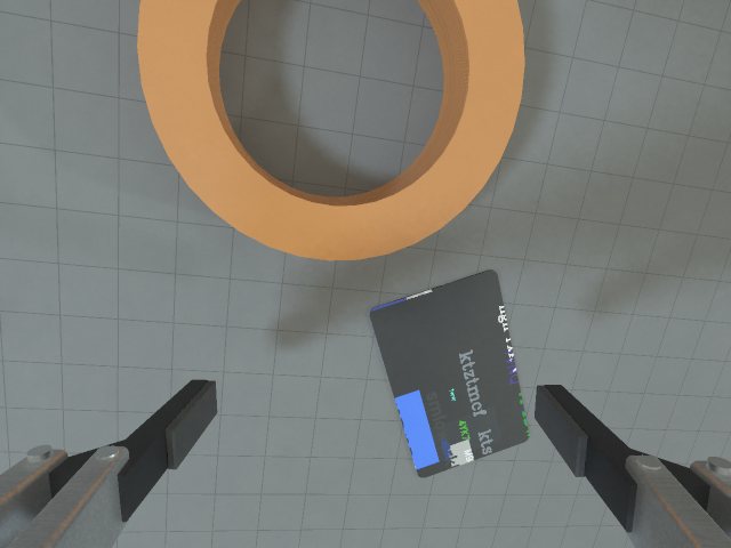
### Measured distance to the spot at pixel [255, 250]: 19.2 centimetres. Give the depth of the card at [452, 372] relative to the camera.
The distance between the lens and the card at [452, 372] is 22.3 centimetres.

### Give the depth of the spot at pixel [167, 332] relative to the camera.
Along the camera's viewing axis, the spot at pixel [167, 332] is 19.6 centimetres out.

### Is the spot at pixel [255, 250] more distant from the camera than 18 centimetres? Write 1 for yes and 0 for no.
1

